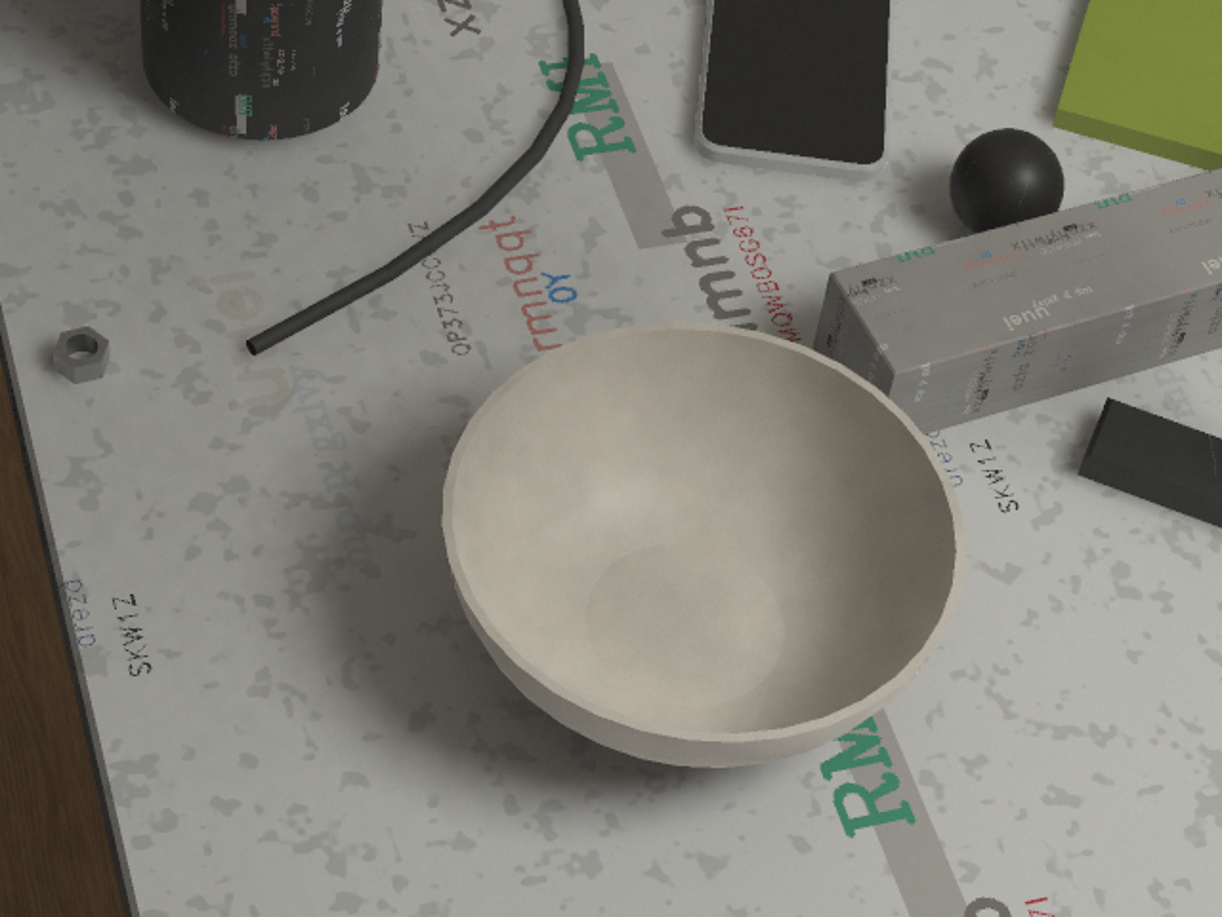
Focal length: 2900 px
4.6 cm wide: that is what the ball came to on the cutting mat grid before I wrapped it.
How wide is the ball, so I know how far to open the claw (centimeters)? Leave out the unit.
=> 4.6
